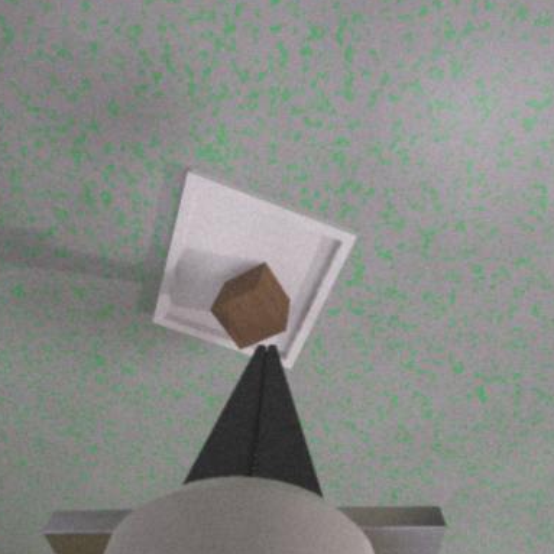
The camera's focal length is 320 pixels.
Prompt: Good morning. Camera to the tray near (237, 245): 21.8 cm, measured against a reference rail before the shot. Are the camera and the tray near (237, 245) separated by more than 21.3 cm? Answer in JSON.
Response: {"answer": true}

